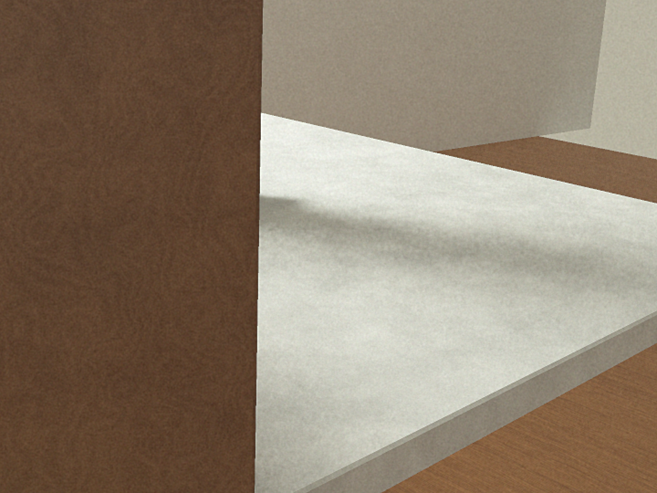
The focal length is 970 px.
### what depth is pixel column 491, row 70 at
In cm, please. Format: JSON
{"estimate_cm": 504.7}

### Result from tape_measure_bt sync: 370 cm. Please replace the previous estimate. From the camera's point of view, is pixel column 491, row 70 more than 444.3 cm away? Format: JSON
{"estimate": false}

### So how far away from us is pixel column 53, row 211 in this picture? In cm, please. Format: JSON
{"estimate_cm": 27.3}

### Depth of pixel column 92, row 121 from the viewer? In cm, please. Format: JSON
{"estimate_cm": 27.1}

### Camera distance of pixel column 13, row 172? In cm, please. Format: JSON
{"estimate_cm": 26.3}

